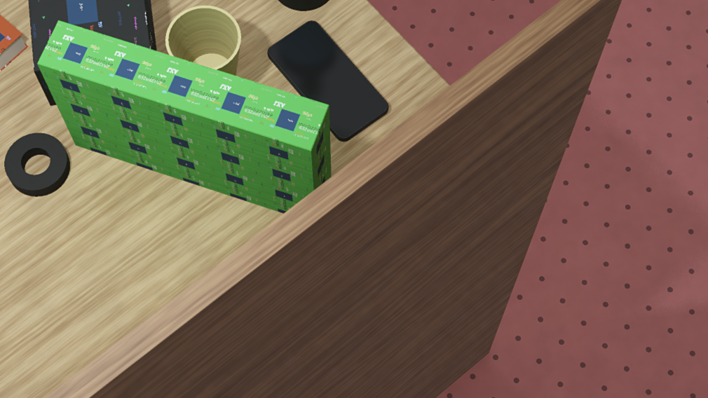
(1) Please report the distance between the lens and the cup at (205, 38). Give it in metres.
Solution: Around 1.47 meters.
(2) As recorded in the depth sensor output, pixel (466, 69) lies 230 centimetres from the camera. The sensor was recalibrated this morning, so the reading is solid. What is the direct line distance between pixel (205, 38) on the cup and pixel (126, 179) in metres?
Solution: Around 0.18 meters.
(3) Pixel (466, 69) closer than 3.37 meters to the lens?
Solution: Yes.
